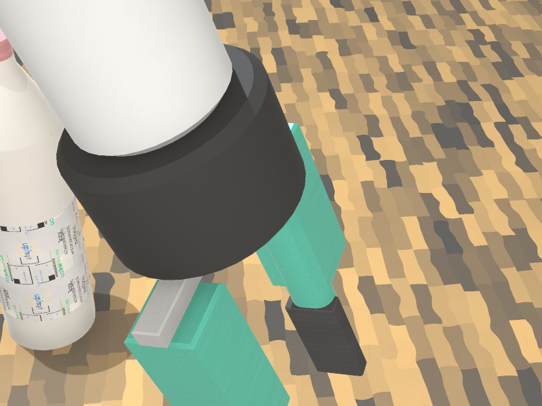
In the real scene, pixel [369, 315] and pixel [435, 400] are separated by 12 cm, point to point.
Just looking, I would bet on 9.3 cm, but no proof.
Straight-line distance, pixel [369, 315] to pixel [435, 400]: 12 cm.
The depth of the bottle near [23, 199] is 67.6 cm.
